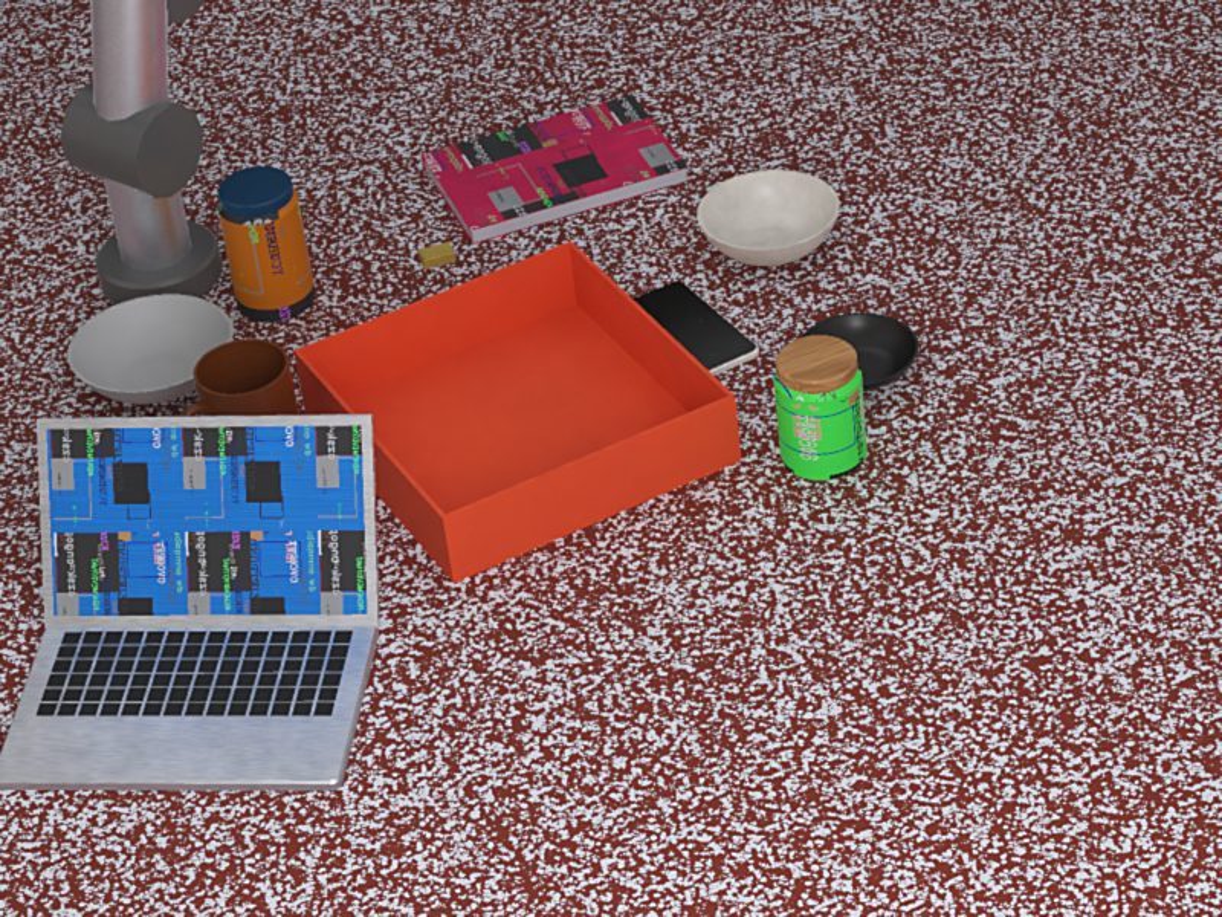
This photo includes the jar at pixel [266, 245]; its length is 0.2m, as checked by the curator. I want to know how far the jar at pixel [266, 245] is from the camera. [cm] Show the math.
Physical size ≈ 20.0 cm (your figure)
Endpoints: (250, 167), (281, 321)
Size in pixels = √((281 - 250)² + (321 - 167)²) = 157 px
Focal length ≈ 3580 px
Depth = focal length · physical size / size in pixels = 3580 · 20.0 / 157 = 456.1 cm
